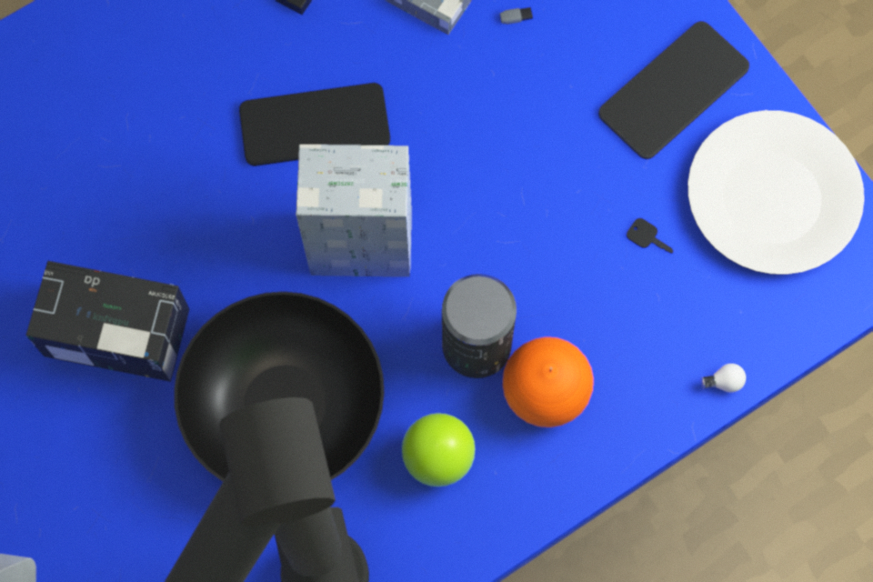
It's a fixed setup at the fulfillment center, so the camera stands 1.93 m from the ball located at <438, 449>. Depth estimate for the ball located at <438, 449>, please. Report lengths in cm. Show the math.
Depth ≈ 193.0 cm, as given
Answer: 193.0 cm
